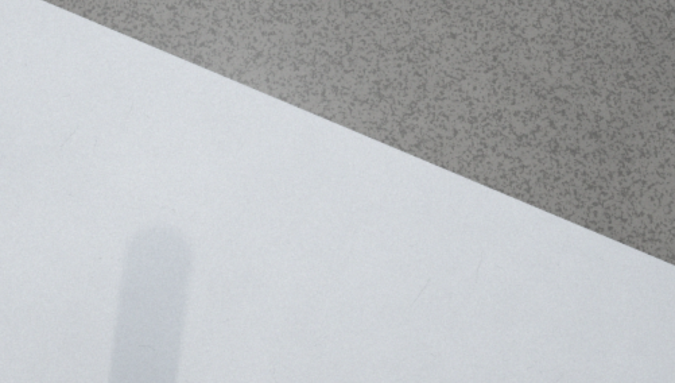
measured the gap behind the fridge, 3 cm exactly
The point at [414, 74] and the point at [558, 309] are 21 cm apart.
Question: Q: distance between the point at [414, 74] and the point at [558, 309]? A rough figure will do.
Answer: I get 21 cm.

